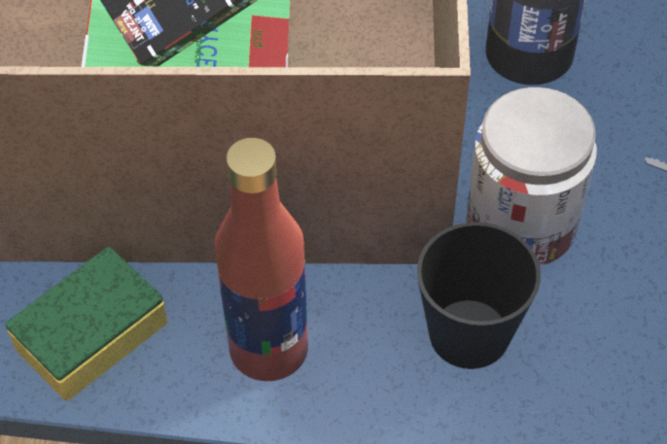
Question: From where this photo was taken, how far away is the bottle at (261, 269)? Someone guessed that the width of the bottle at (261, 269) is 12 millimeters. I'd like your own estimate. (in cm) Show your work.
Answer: Actual span ≈ 5.8 cm
Opposite edges: (216, 261), (304, 257)
Apparent span = √((304 − 216)² + (261 − 257)²) = 88 px
Focal length ≈ 1400 px
Distance from the camera = focal length × actual span ÷ apparent span = 1400 × 5.8 ÷ 88 = 92.3 cm
